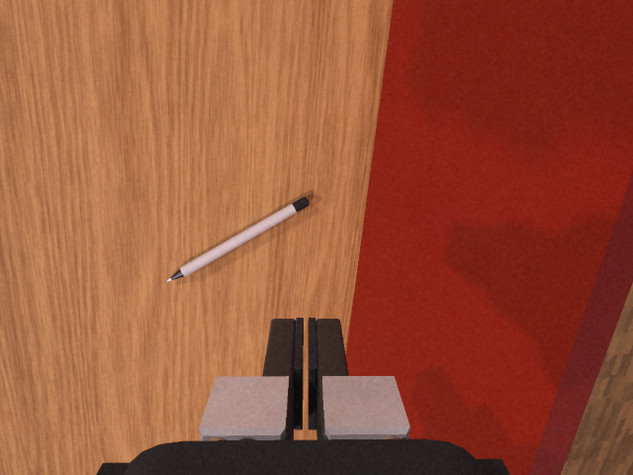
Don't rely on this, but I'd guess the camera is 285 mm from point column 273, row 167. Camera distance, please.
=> 261 mm.
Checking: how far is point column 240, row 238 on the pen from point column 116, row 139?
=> 98 mm.
